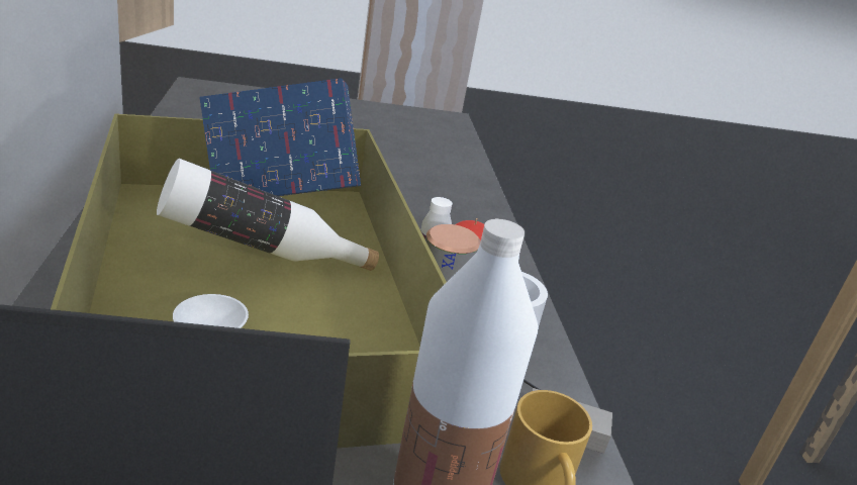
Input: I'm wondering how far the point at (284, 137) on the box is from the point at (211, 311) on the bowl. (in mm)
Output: Approximately 274 mm
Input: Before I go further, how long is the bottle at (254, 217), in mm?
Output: Approximately 305 mm
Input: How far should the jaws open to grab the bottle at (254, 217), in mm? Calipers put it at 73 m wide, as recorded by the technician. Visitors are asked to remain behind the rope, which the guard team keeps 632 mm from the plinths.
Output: Roughly 73 mm. The 73 m figure must have the wrong number or unit.
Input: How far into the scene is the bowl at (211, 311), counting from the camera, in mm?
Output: Approximately 856 mm
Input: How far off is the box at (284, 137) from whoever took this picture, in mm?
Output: Approximately 984 mm
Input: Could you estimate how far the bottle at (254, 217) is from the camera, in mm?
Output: Approximately 885 mm
